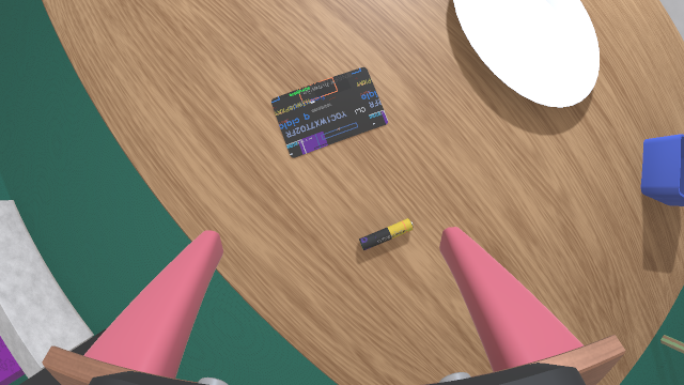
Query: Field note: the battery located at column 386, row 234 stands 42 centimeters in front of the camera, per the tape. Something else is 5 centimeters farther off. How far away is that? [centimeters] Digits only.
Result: 47
